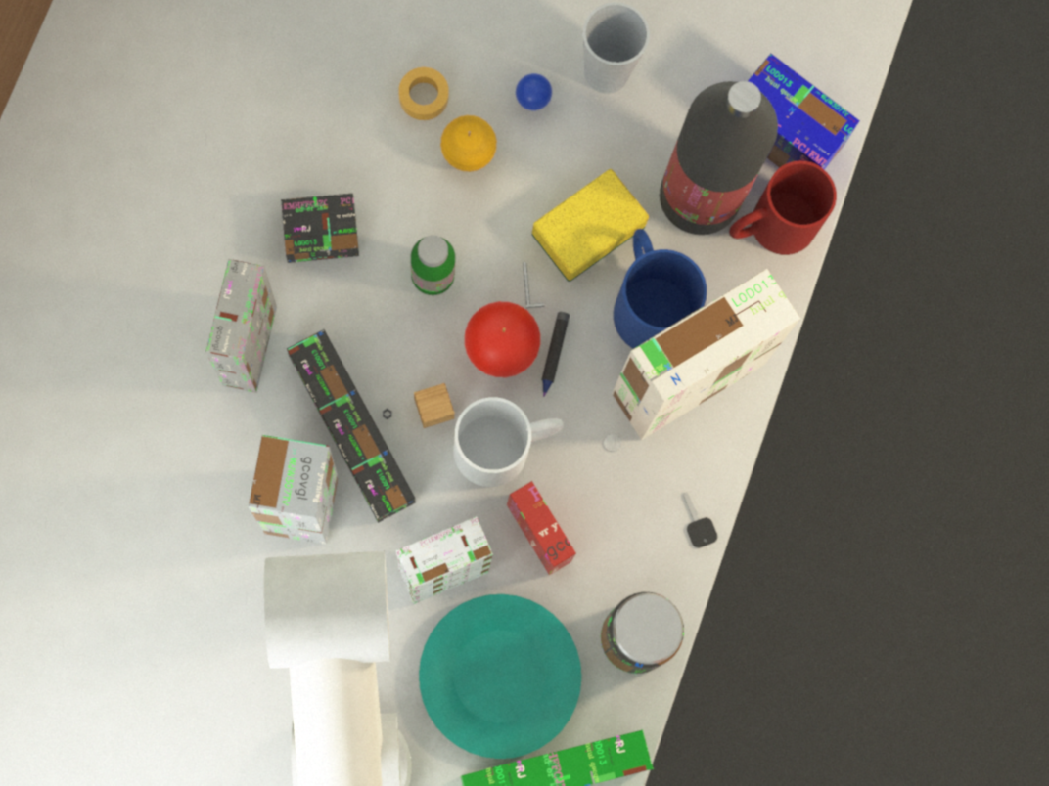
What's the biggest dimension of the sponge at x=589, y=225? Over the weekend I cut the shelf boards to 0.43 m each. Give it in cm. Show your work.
Depth ≈ 210.9 cm
Edges: (548, 254), (631, 194)
Span in pixels = √((631 − 548)² + (254 − 194)²) = 102 px
Focal length ≈ 2020 px
Actual span = depth × span in pixels ÷ focal length = 210.9 × 102 ÷ 2020 = 10.6 cm
